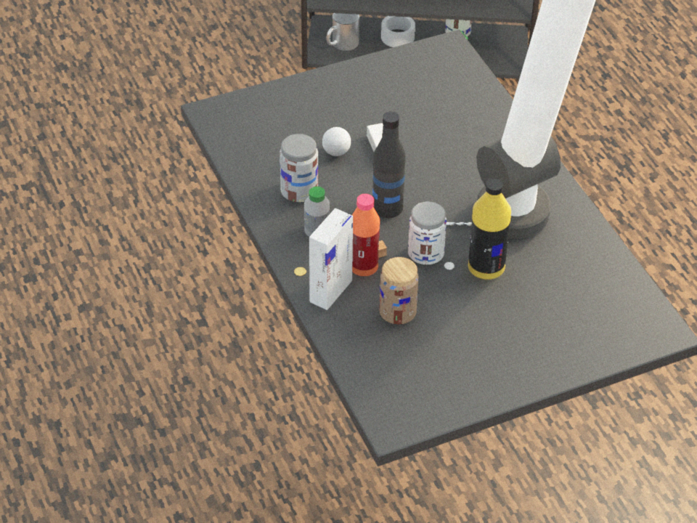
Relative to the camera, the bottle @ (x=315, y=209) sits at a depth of 310 centimetres.
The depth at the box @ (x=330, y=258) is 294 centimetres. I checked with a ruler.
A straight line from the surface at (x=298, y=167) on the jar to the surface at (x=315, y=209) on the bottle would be 10 centimetres long.
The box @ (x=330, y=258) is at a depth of 294 centimetres.
